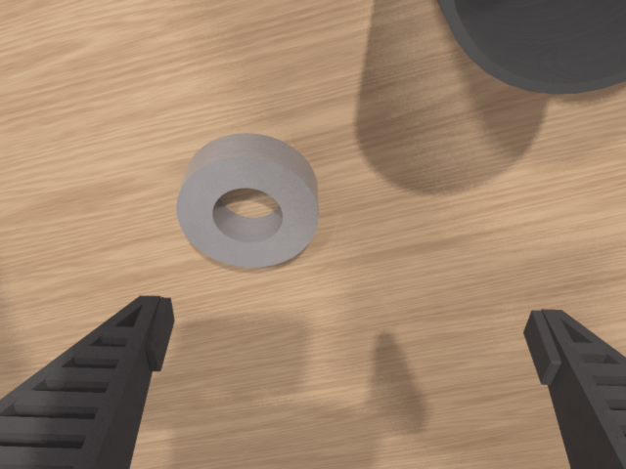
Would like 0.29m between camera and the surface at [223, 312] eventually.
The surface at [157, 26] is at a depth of 0.23m.
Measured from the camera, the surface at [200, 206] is 0.26m away.
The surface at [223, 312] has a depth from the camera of 0.34m.
